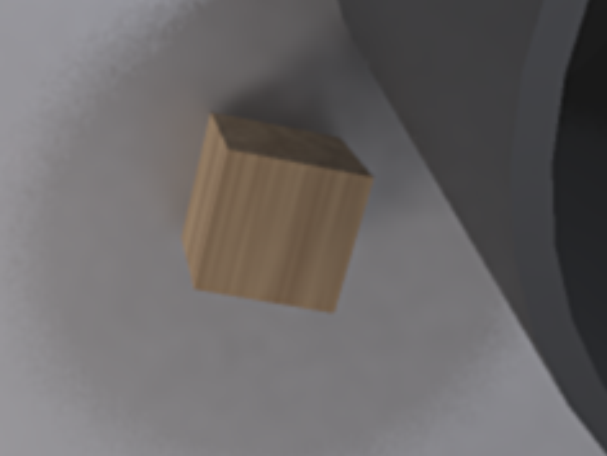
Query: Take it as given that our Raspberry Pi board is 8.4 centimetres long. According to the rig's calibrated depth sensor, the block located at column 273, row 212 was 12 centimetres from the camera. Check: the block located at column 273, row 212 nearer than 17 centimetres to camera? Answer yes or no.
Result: yes
